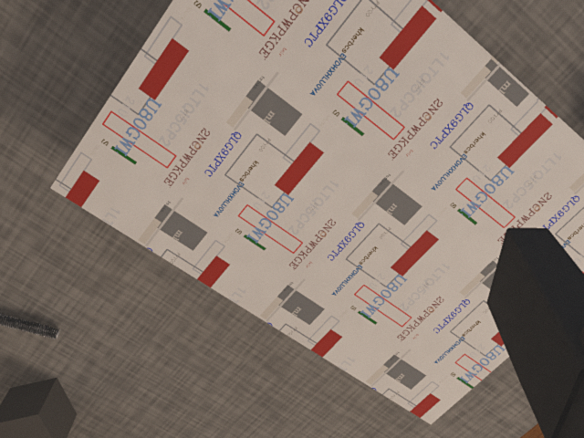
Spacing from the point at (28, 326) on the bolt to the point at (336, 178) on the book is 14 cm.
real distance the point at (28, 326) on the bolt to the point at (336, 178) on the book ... 14 cm
